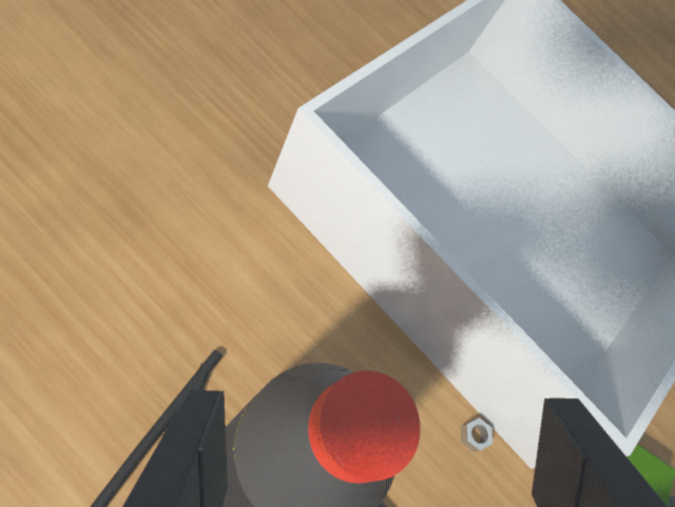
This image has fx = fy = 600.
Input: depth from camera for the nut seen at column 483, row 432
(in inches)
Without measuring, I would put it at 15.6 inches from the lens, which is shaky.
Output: 13.9 inches
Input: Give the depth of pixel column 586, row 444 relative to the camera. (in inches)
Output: 4.1 inches
